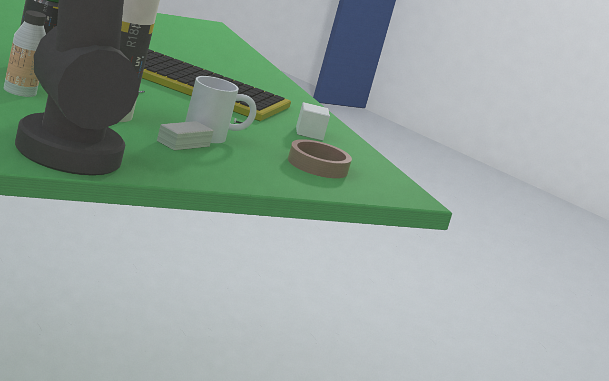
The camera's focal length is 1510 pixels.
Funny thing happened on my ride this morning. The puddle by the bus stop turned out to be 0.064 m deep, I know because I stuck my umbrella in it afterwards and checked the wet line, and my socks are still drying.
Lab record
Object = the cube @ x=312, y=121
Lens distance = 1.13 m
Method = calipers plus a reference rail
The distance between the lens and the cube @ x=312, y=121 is 1.13 m.
